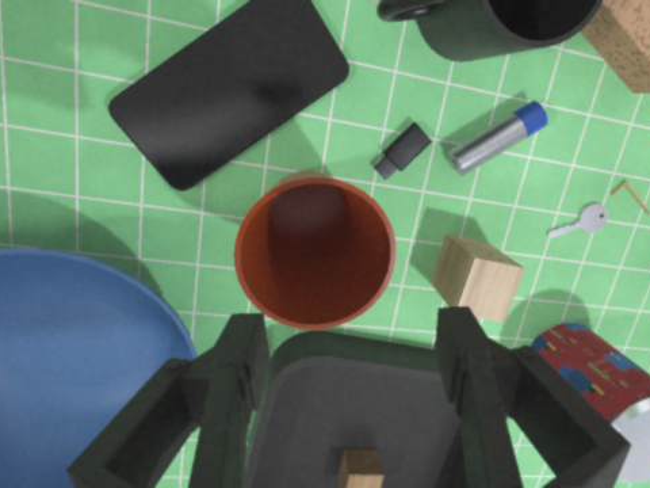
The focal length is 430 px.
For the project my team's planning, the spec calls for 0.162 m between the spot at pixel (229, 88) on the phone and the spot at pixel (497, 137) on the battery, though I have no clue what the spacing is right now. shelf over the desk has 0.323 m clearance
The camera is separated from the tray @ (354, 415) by 0.375 m.
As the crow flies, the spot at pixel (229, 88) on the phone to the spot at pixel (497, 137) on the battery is 0.181 m.
